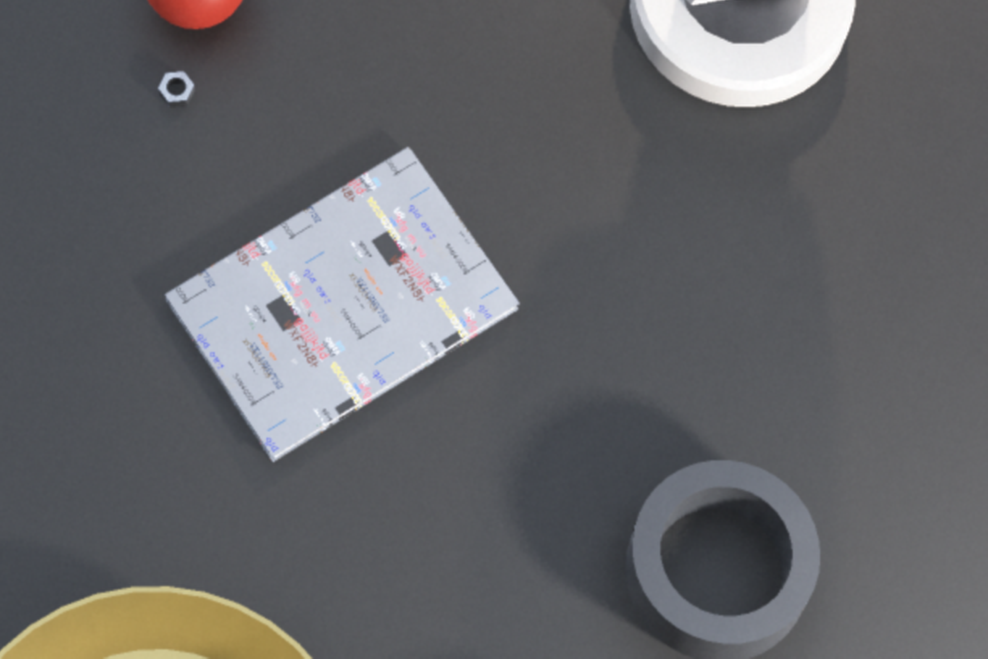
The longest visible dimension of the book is 18 cm.
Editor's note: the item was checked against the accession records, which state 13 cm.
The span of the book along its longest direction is 13 cm.
